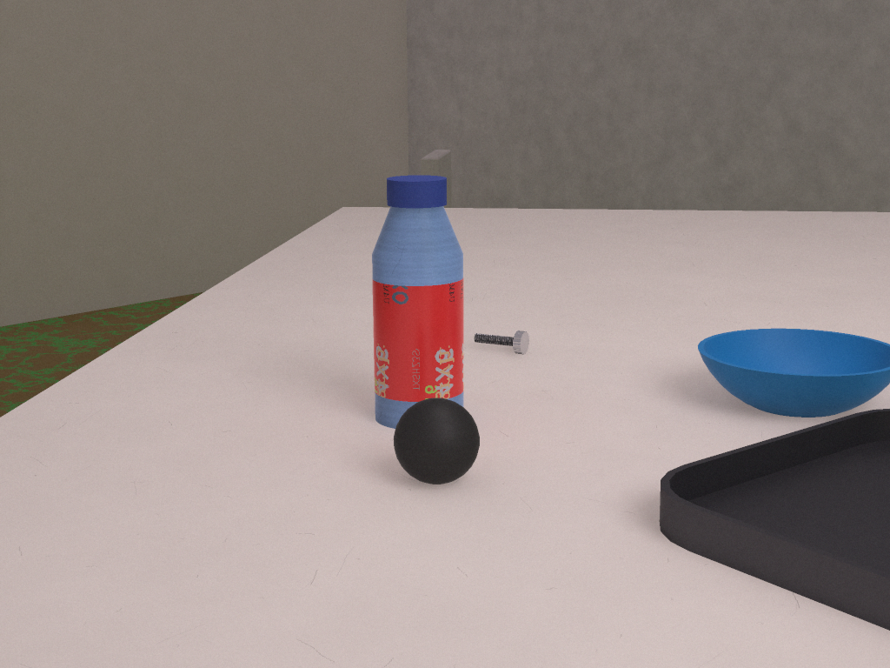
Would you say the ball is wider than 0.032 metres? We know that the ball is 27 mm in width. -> no
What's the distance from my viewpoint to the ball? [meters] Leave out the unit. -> 0.406
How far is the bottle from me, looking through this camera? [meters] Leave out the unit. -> 0.468
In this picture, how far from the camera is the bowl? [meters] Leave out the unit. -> 0.535
